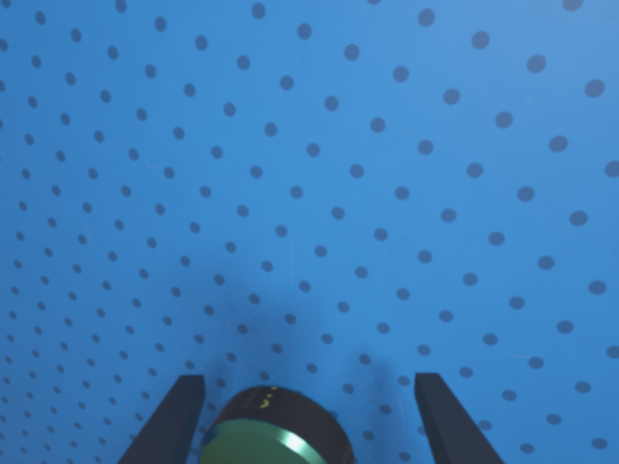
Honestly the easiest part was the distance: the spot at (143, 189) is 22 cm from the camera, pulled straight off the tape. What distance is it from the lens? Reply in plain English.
It's 22 cm away.

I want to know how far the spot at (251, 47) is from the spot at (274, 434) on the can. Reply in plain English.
Straight line: 16.9 cm.

